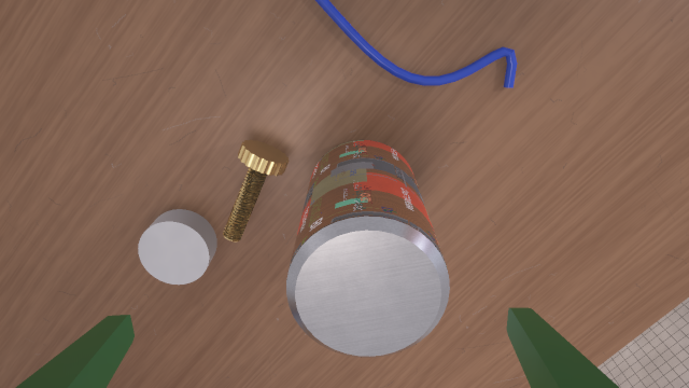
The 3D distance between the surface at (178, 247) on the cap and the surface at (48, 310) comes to 122 mm.
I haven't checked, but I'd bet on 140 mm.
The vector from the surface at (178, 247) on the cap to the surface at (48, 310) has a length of 122 mm.
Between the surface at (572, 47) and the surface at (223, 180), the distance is 219 mm.
